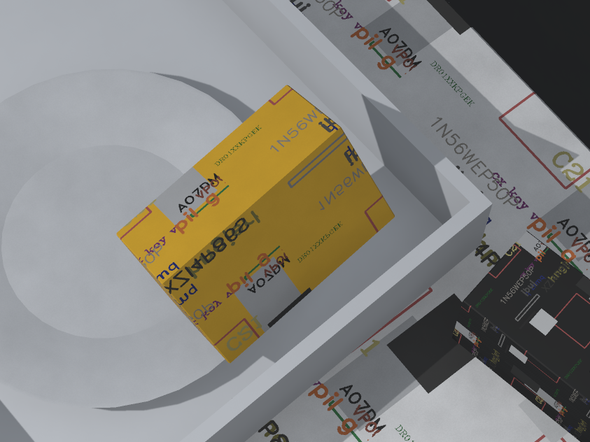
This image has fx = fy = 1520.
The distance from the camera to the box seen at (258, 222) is 38.2 inches.
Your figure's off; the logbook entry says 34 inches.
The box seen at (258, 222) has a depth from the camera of 34 inches.
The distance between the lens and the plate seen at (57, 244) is 38.1 inches.
